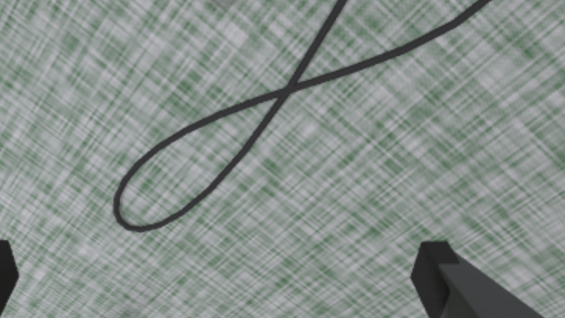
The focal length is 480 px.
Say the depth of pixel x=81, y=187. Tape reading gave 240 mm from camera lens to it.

I'll go with the given 240 mm.

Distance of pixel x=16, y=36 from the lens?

The depth is 203 mm.

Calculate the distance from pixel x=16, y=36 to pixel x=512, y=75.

210 mm

